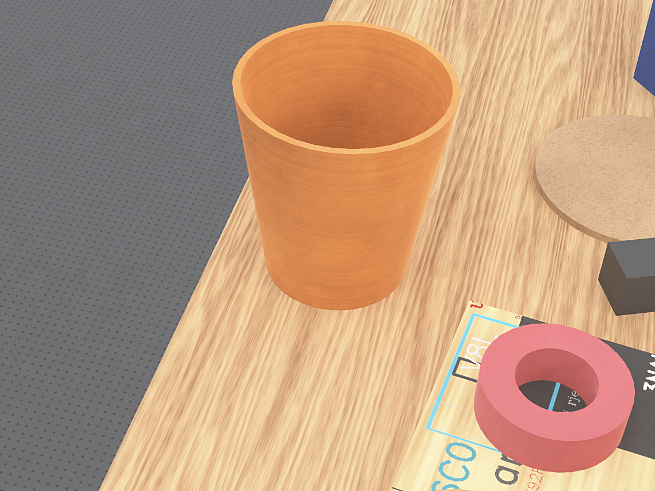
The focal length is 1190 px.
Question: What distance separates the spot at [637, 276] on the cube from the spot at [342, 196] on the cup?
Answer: 0.135 m.

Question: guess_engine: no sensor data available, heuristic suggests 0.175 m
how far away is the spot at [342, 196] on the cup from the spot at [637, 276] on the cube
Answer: 0.135 m.

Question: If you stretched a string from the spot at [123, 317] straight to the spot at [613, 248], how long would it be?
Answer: 1.325 m.

